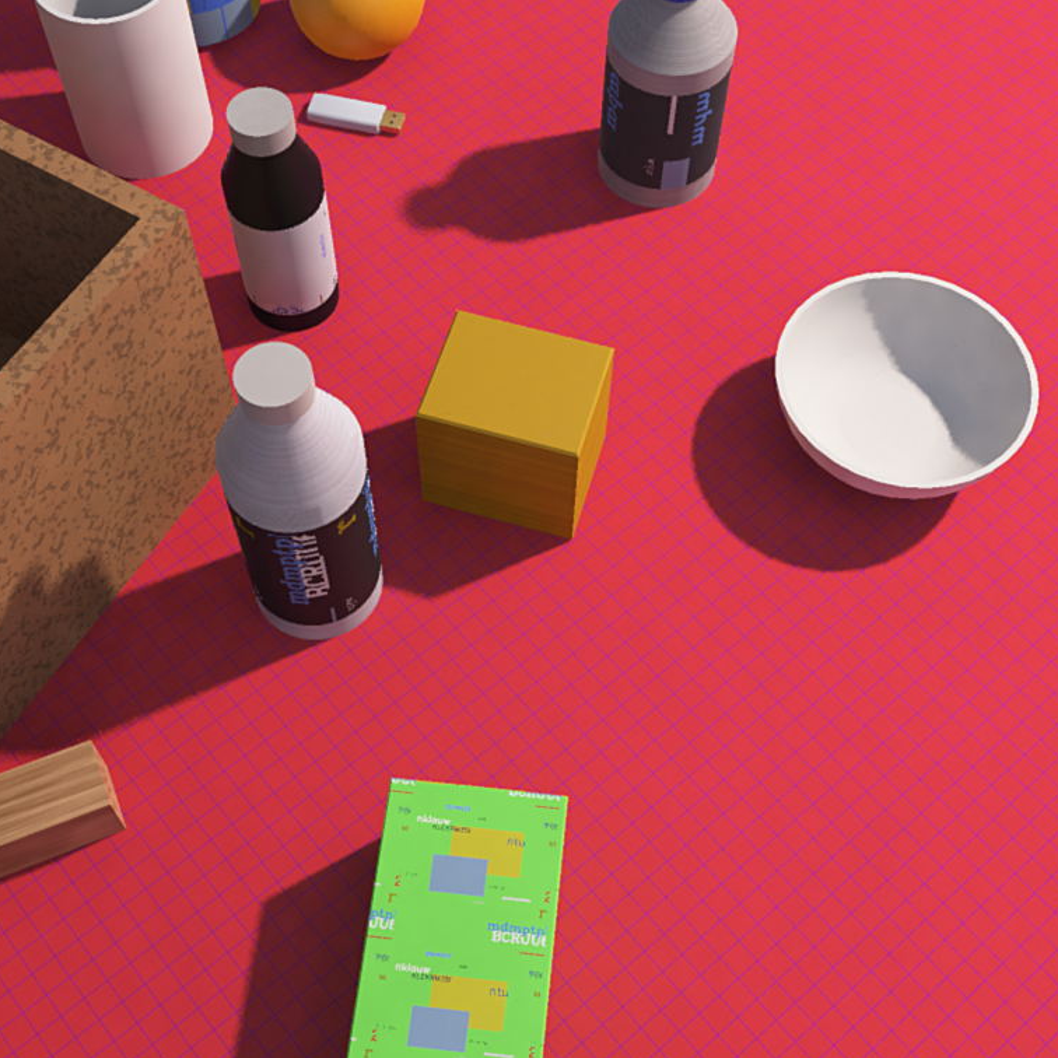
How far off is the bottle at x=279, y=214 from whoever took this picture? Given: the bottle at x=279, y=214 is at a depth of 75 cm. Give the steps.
Distance = 75.0 cm, as given
So the depth is 75.0 cm.
